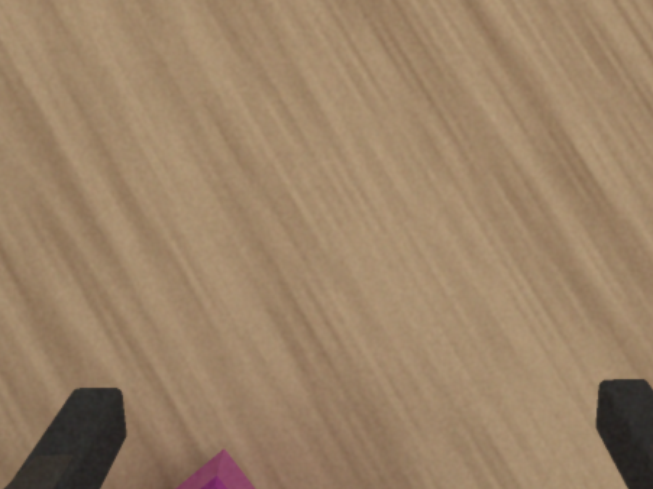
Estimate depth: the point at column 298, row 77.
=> about 220 millimeters
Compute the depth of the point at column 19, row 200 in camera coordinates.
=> about 208 millimeters
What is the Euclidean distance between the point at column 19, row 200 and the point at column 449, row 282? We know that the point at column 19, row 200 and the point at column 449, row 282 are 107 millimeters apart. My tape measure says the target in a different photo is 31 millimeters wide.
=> 107 millimeters
